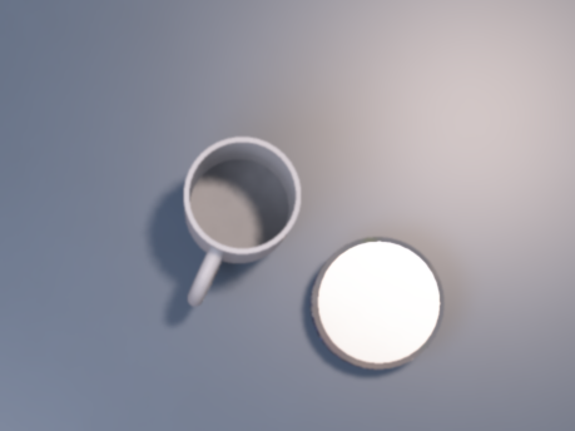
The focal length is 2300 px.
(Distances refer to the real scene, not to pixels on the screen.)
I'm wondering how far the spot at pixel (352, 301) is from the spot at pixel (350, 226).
A string stretched from the spot at pixel (350, 226) to the spot at pixel (352, 301) would measure 0.06 m.
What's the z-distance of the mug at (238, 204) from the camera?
The distance between the lens and the mug at (238, 204) is 1.51 m.
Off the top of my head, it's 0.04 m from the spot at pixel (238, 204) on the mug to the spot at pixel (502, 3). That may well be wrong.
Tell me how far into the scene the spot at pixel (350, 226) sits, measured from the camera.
The spot at pixel (350, 226) has a depth from the camera of 1.52 m.
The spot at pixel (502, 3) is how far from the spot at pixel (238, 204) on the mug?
A string stretched from the spot at pixel (238, 204) on the mug to the spot at pixel (502, 3) would measure 0.22 m.
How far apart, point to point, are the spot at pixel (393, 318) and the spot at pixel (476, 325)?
From the spot at pixel (393, 318) to the spot at pixel (476, 325) it is 0.07 m.
